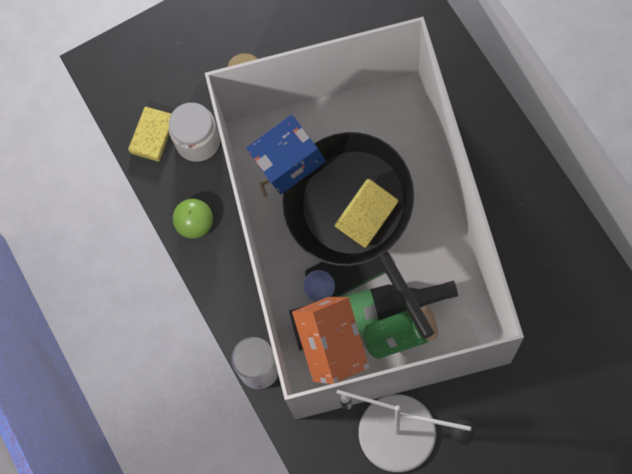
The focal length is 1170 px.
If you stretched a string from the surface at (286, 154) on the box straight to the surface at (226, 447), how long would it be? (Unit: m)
Just about 1 m.
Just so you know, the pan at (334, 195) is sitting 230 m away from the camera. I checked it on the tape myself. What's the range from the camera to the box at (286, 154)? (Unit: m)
Depth: 2.03 m.
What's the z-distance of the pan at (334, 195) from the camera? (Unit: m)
Roughly 2.12 m. The 230 m figure must have the wrong number or unit.
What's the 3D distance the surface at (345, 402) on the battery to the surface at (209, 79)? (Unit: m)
Straight line: 0.63 m.
